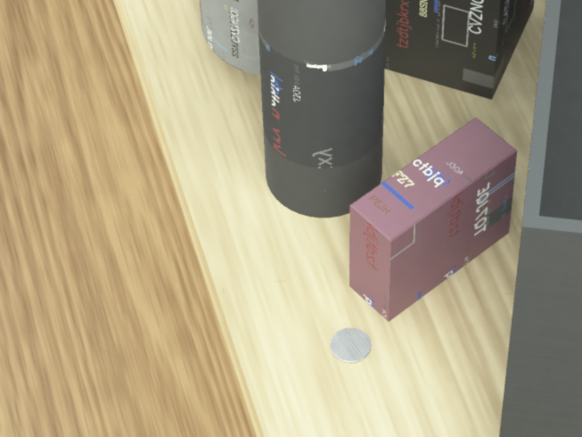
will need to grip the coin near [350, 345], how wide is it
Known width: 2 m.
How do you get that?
2 m can't be right, so I'll go by the picture.
Depth: about 98.9 cm
Opposite edges: (331, 345), (371, 345)
Span in pixels = 371 - 331 = 40 px
Focal length: about 2060 px
True span = depth * span in pixels / focal length = 98.9 * 40 / 2060 = 1.9 cm
